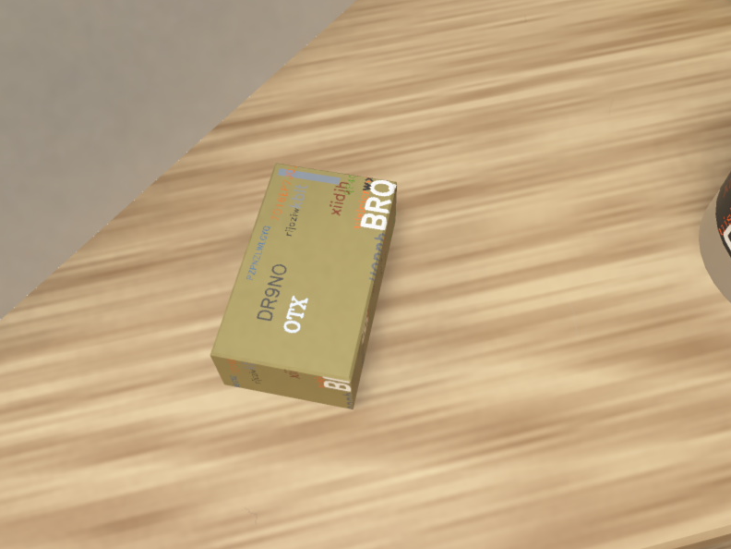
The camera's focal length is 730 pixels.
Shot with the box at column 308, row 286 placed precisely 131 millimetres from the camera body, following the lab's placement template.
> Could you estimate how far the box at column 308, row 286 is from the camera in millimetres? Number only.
131
